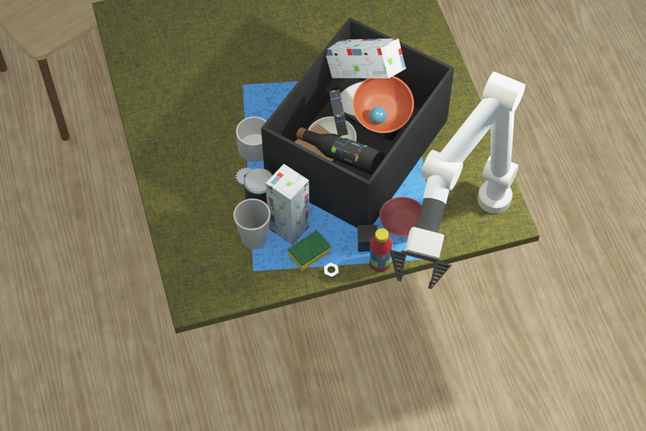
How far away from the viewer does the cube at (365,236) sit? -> approx. 3.08 m
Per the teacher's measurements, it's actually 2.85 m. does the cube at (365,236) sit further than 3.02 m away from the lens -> no
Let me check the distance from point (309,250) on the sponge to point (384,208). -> approx. 0.2 m
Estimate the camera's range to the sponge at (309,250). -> approx. 2.85 m
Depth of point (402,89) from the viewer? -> approx. 2.89 m
